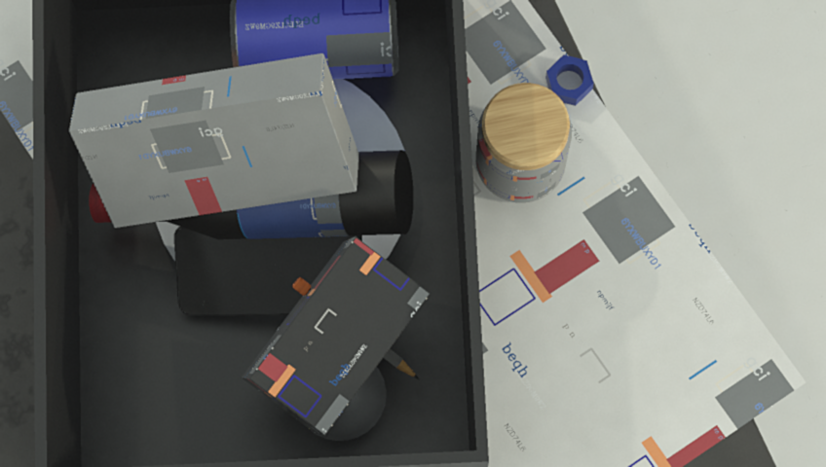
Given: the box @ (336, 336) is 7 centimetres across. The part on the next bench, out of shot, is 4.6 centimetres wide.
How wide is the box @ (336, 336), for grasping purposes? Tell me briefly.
7 centimetres wide.
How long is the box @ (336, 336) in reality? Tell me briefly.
13 centimetres end to end.
